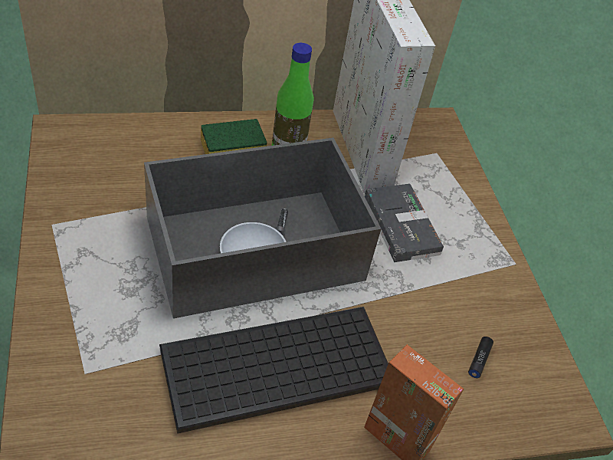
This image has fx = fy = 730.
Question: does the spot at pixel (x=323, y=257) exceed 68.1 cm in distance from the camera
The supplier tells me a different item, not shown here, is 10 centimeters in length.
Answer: Yes.

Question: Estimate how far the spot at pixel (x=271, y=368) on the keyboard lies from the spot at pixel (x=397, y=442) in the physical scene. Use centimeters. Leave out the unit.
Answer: 19.2

